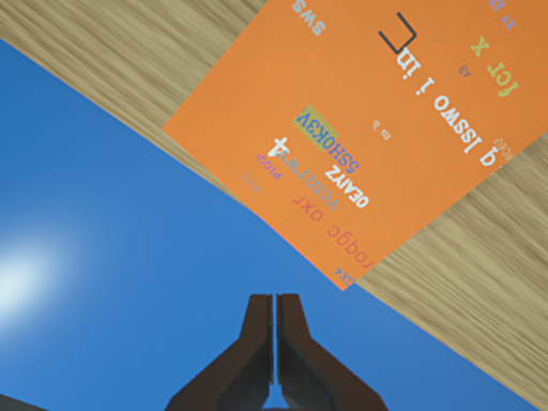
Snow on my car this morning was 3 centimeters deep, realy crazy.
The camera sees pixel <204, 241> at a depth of 26 centimeters.
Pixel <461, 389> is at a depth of 31 centimeters.
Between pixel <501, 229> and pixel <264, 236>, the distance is 17 centimeters.
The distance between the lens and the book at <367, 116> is 19 centimeters.
